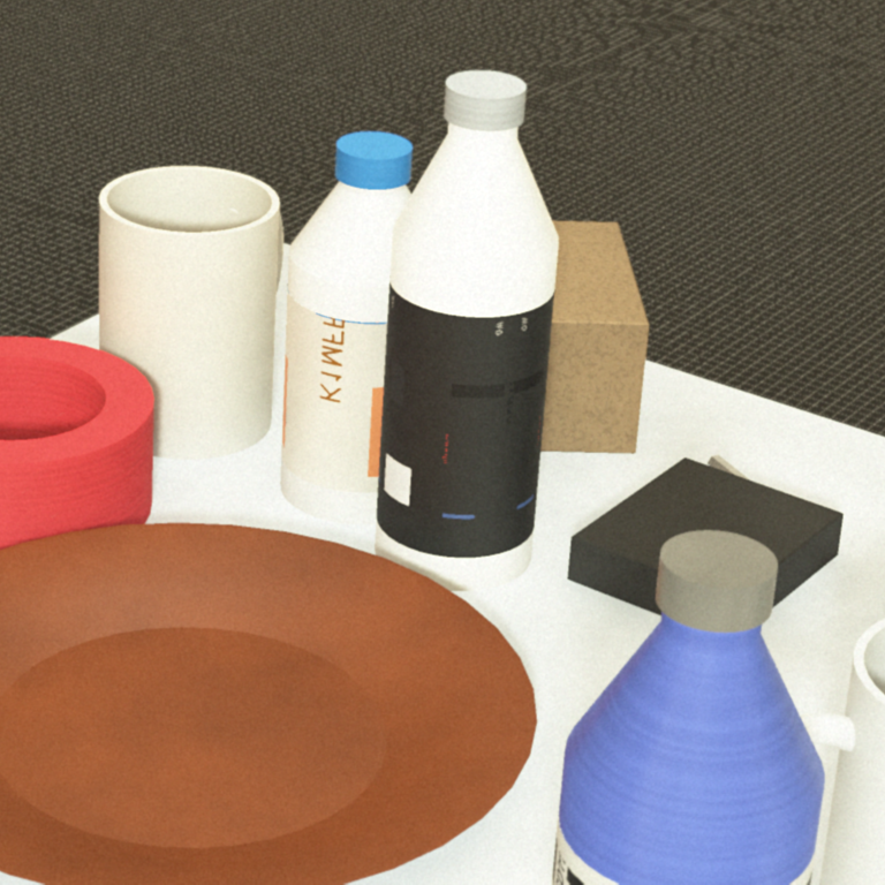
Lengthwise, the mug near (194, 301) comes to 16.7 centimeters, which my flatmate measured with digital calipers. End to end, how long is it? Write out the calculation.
Physical size = 16.7 cm (from the question)
Answer: 16.7 cm
